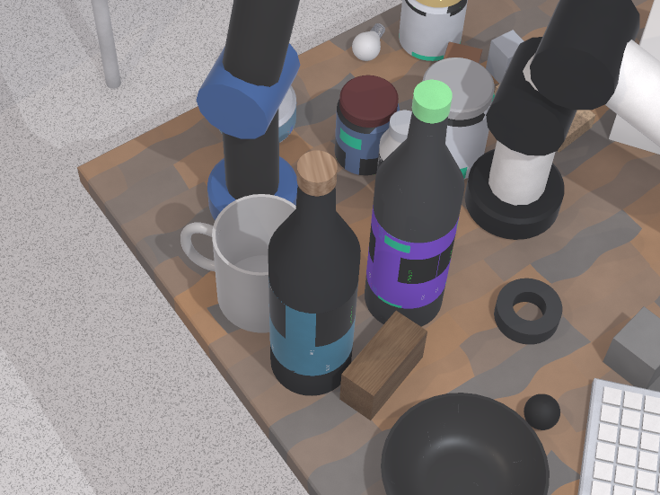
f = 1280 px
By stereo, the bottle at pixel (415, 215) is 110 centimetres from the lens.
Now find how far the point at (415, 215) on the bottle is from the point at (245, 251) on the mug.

24.7 centimetres

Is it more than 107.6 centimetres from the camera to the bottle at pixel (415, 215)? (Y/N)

Y

